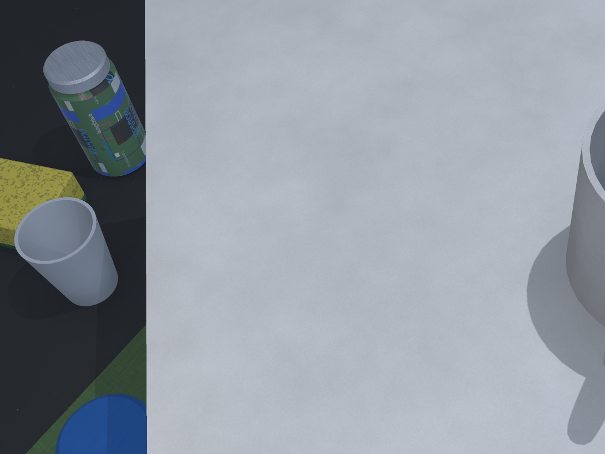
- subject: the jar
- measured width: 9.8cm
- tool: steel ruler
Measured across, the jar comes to 9.8cm.
